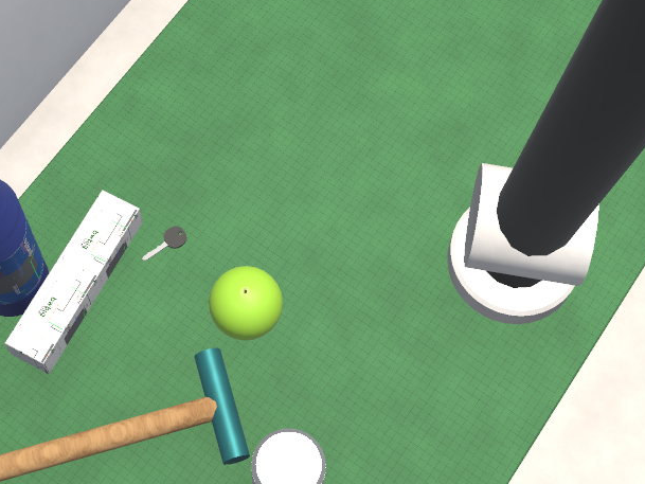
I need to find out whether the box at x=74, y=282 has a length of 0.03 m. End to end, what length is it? Roughly 0.19 m.
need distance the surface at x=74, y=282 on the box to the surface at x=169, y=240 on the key Roughly 0.11 m.
